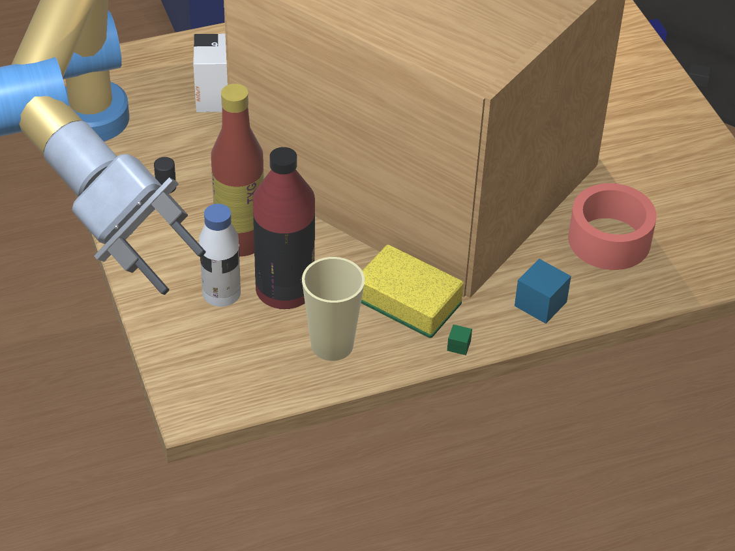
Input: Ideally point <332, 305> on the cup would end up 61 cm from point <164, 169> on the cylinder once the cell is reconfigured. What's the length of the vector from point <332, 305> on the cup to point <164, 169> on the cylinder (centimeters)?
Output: As the crow flies, point <332, 305> on the cup to point <164, 169> on the cylinder is 35 cm.
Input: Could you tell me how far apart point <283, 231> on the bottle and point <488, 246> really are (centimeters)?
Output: In the real scene, point <283, 231> on the bottle and point <488, 246> are separated by 25 cm, point to point.
